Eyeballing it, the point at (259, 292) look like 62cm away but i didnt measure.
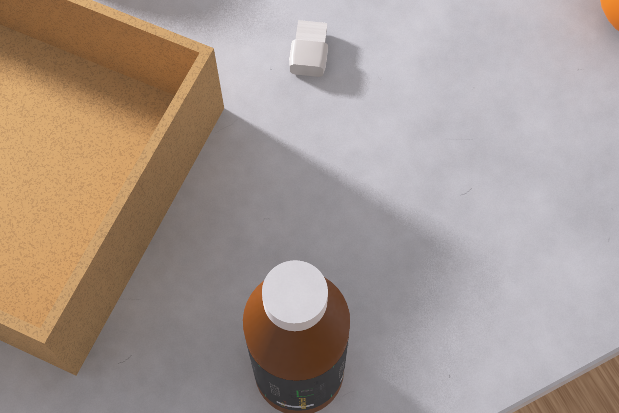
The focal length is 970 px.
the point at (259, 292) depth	47.5cm
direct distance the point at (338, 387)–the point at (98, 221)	18.7cm
